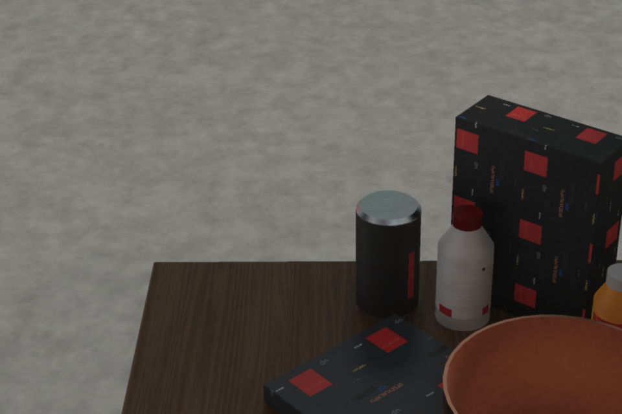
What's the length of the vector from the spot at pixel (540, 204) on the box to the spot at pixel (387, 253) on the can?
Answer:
0.5 feet
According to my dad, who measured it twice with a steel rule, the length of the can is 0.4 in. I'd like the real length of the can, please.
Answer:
About 0.4 feet, going by the photo. Is 0.4 in a typo?
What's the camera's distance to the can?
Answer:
4.4 feet
